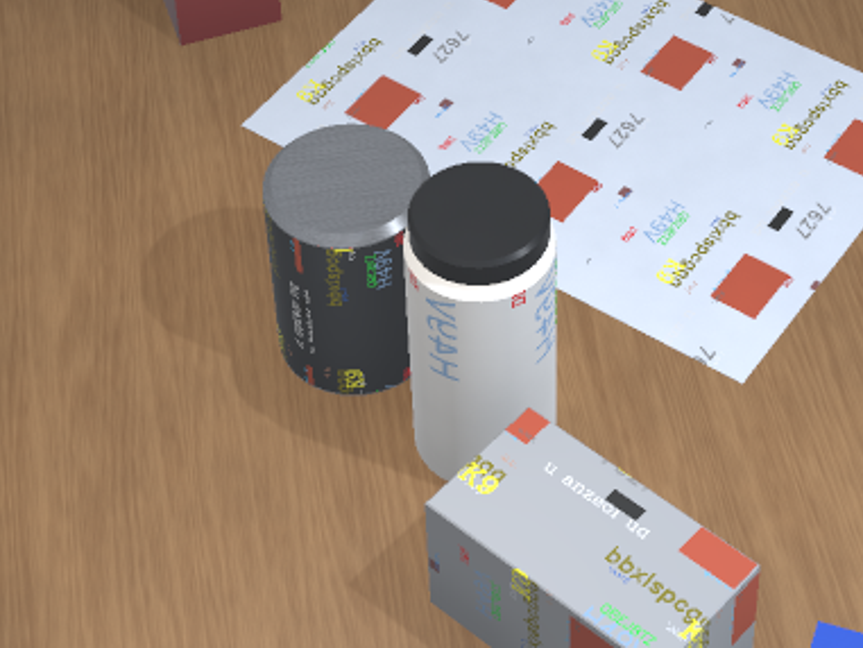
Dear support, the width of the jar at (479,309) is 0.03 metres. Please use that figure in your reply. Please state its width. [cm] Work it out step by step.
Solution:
Actual size = 3.0 cm (your figure)
There's nothing to calculate: the width is 3.0 cm.
